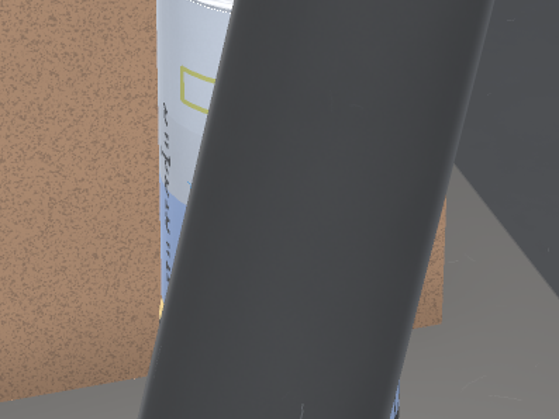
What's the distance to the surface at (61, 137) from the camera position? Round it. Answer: Around 42 inches.
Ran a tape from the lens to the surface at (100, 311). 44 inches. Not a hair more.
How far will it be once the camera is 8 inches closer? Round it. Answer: That would be 36 inches.
